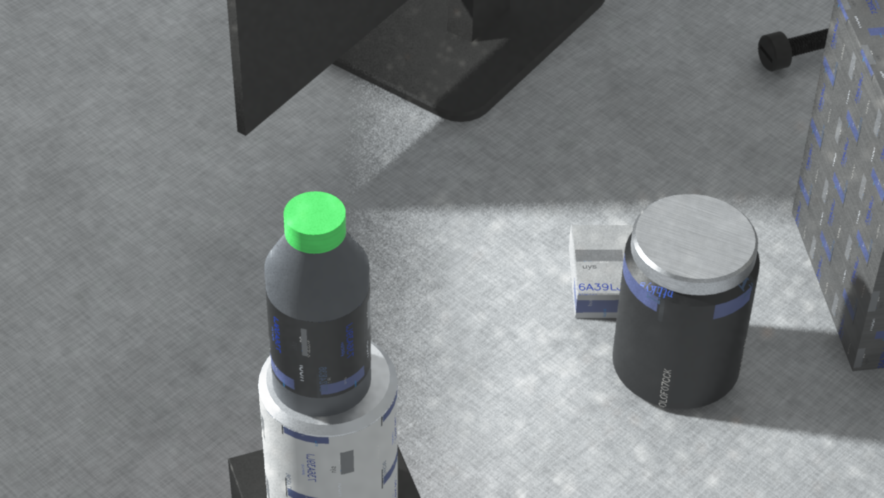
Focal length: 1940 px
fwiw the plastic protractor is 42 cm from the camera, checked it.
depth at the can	101 cm
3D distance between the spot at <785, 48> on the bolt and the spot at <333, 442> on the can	69 cm
